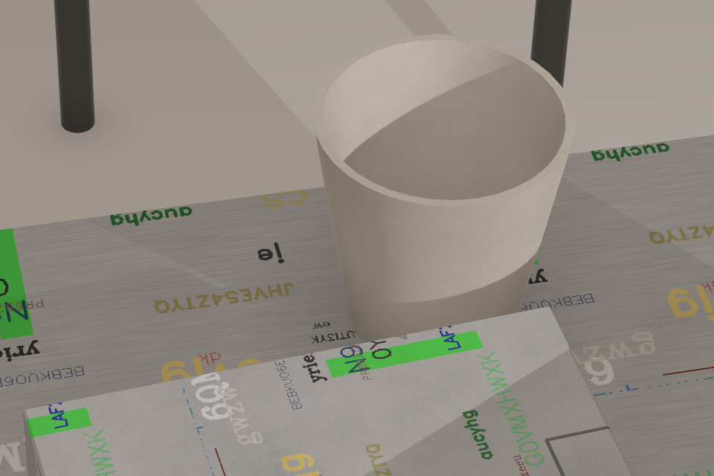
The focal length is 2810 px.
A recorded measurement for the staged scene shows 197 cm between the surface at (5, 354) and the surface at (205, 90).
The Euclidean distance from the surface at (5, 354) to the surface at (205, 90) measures 197 cm.
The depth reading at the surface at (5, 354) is 133 cm.
